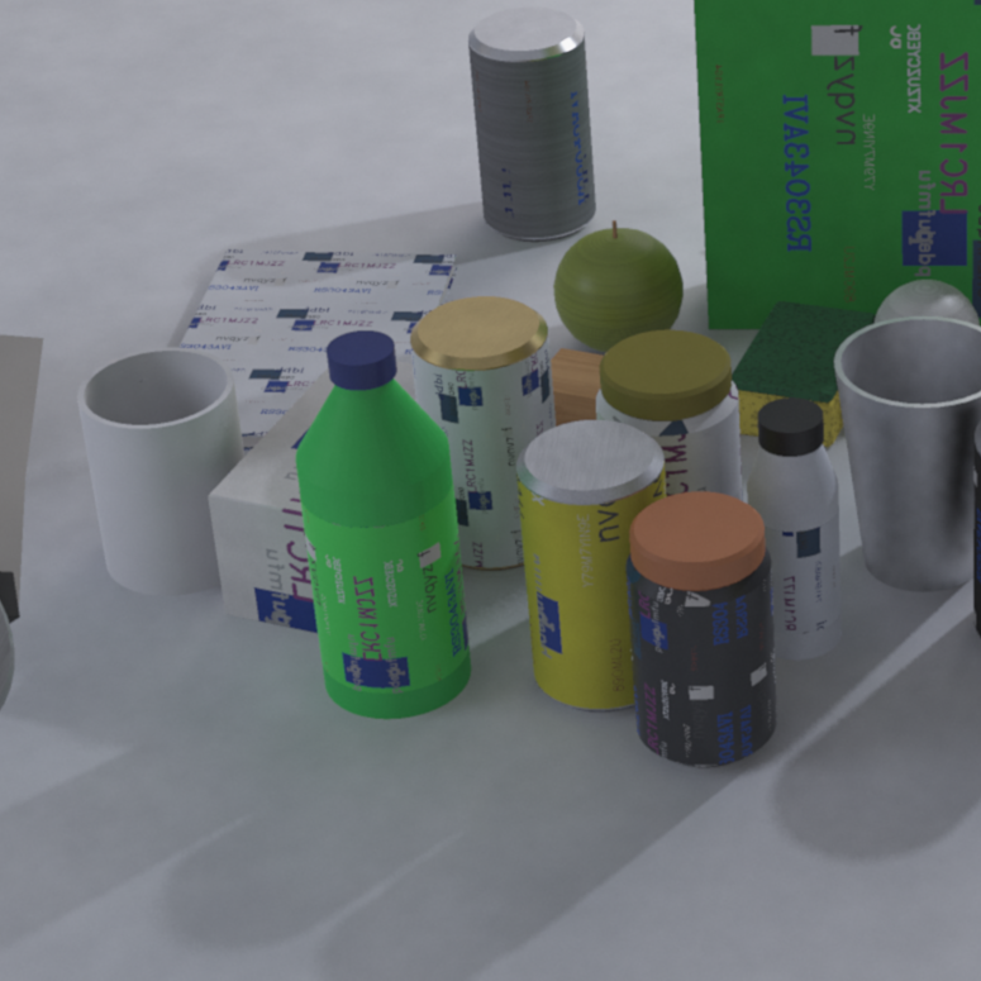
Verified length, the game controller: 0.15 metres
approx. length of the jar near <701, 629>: 0.12 metres.
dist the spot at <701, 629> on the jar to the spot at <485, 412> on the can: 0.19 metres.
